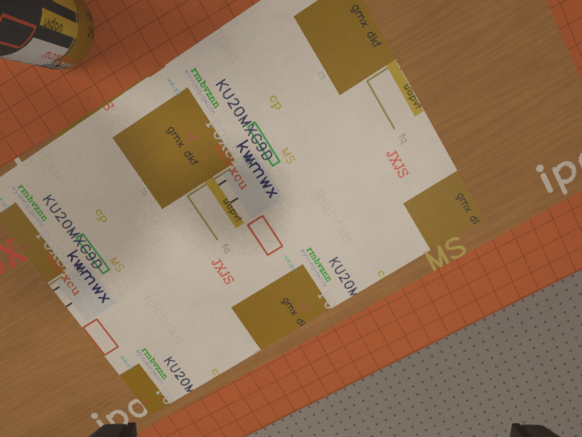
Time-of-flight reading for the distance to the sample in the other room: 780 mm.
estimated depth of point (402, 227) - 343 mm
